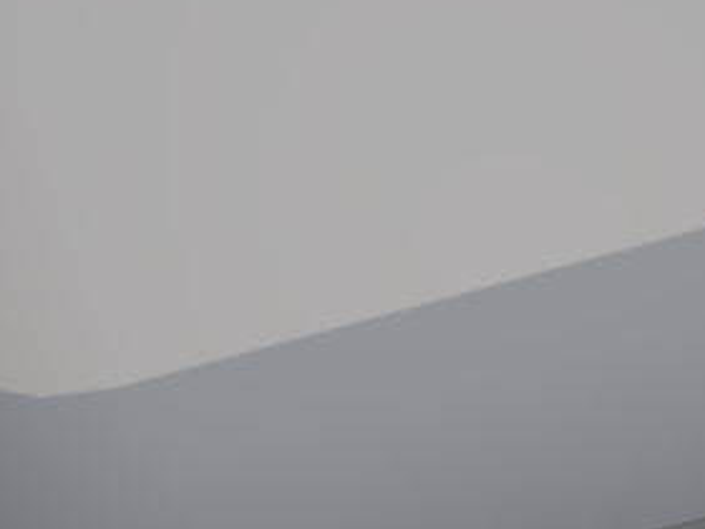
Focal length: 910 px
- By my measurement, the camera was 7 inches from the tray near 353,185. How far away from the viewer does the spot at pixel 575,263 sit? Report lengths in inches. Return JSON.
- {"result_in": 7.2}
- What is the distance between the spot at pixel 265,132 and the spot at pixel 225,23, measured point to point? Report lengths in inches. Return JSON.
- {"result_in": 0.9}
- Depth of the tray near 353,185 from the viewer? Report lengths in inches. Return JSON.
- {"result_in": 7}
